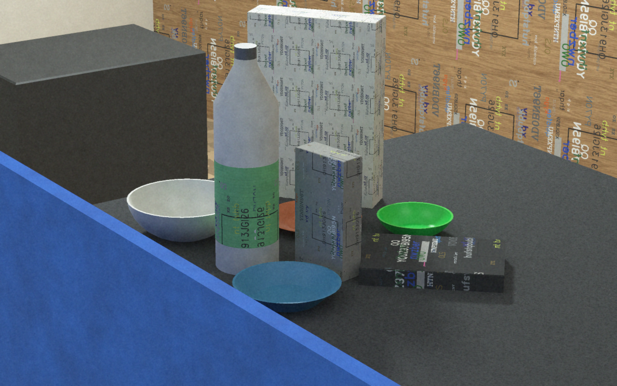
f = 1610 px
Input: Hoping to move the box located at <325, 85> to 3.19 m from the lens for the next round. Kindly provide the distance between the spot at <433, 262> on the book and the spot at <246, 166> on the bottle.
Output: 0.28 m
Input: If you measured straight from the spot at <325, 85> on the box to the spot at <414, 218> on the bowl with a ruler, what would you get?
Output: 0.24 m
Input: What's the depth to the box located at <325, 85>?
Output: 2.41 m
